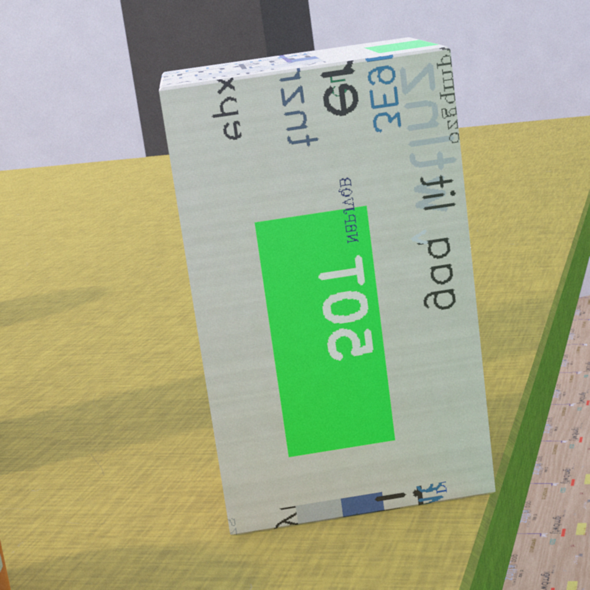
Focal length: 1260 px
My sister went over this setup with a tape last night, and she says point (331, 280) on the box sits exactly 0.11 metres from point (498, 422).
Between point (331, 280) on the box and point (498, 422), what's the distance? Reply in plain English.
The direct distance between point (331, 280) on the box and point (498, 422) works out to 0.11 metres.
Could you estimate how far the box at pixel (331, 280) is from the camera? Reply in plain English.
The z-distance from the camera to the box at pixel (331, 280) is 0.36 metres.
